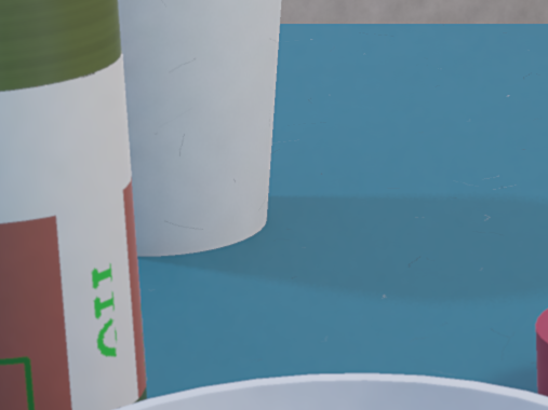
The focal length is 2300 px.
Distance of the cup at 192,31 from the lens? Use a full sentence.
The distance between the lens and the cup at 192,31 is 591 millimetres.
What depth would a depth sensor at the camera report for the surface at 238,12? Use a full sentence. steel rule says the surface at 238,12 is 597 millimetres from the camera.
The z-distance from the camera to the surface at 238,12 is 597 millimetres.
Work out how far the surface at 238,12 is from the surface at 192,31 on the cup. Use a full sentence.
The distance from the surface at 192,31 on the cup to the surface at 238,12 is 14 millimetres.
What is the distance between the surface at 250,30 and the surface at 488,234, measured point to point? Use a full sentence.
Measured point to point, the surface at 250,30 and the surface at 488,234 are 84 millimetres apart.
